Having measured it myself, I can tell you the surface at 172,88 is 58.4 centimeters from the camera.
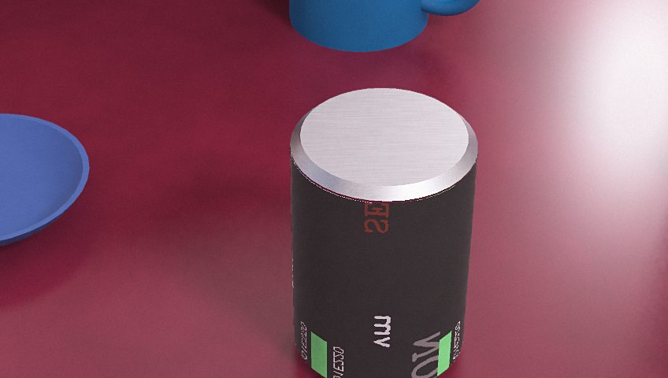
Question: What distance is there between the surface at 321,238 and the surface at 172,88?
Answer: ~18.9 centimeters

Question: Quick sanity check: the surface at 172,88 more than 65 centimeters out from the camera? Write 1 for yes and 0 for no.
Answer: 0

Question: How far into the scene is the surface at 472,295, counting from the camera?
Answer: ~48.4 centimeters

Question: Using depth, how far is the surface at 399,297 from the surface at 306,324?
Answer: ~3.8 centimeters

